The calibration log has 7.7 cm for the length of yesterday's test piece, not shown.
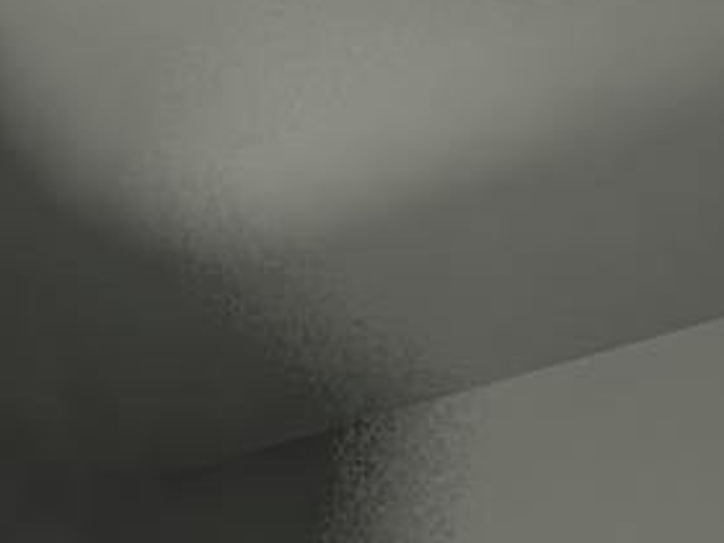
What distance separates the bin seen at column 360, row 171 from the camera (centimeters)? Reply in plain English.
Relative to the camera, the bin seen at column 360, row 171 sits at a depth of 24.8 cm.
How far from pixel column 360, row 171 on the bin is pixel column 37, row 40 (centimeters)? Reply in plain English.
The straight-line distance between pixel column 360, row 171 on the bin and pixel column 37, row 40 is 4.9 cm.
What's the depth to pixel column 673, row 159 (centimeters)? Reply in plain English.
Pixel column 673, row 159 is at a depth of 23.9 cm.
